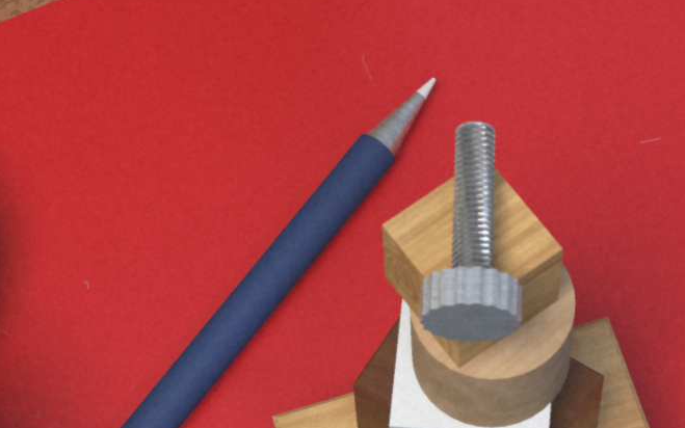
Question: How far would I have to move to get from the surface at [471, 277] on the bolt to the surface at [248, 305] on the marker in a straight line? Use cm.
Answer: 19.3 cm

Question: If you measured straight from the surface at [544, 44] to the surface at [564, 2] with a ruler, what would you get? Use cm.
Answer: 1.4 cm

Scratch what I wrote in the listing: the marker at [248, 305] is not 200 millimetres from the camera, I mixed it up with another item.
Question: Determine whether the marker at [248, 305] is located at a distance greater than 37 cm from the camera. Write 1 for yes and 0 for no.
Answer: 1

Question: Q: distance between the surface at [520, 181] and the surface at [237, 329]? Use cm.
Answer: 8.8 cm

